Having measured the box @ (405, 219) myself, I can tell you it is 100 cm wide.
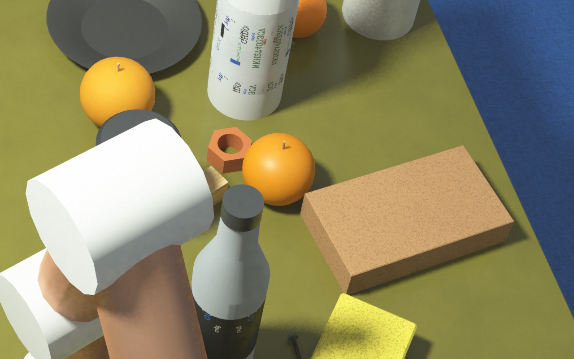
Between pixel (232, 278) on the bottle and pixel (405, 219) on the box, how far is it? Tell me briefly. Roughly 263 millimetres in a straight line.
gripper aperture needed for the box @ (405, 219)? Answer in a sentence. Roughly 103 millimetres. The 100 cm figure must have the wrong number or unit.
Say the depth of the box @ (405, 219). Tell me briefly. About 1112 millimetres.
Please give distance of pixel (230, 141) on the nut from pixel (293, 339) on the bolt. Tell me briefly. Just about 223 millimetres.
